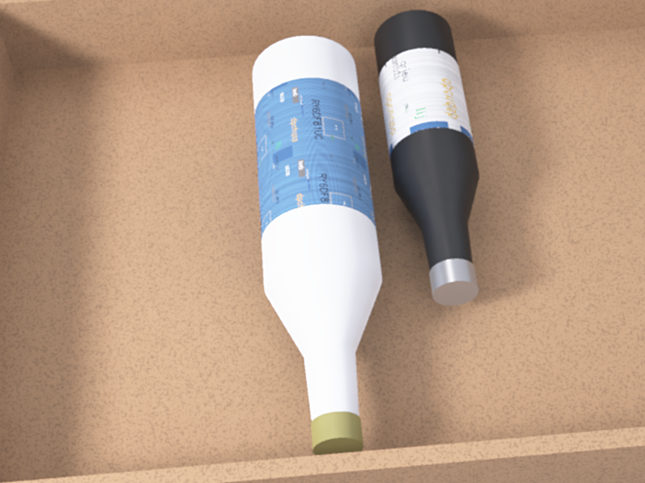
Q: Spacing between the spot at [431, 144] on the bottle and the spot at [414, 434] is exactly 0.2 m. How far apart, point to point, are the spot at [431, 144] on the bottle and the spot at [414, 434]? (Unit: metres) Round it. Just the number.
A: 0.2
